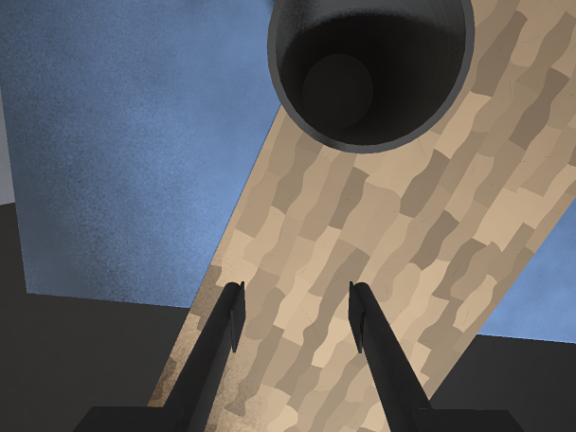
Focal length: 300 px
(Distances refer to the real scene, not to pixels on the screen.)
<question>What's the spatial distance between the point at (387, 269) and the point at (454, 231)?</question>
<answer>5.3 centimetres</answer>
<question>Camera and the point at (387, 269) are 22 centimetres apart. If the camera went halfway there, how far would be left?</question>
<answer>11 centimetres</answer>
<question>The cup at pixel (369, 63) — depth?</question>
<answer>18 centimetres</answer>
